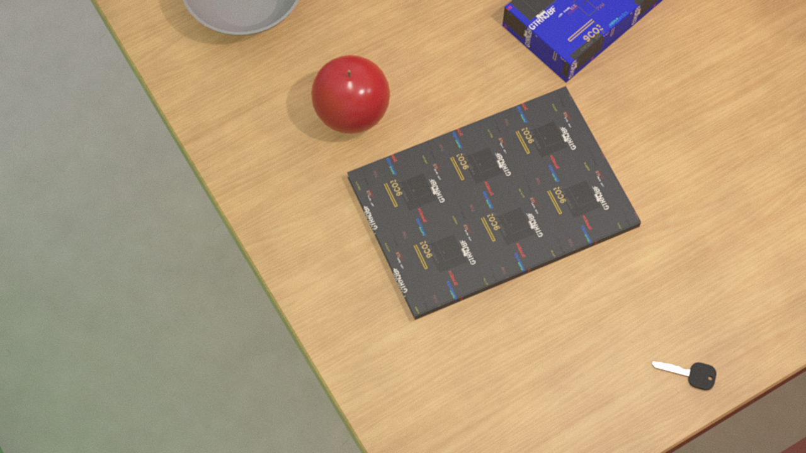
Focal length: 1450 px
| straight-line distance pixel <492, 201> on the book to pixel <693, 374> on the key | 0.25 meters. |
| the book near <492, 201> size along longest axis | 0.24 meters. |
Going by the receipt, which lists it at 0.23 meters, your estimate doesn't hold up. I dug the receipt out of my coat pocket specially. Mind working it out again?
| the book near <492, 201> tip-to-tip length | 0.23 meters. |
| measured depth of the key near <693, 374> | 1.29 meters. |
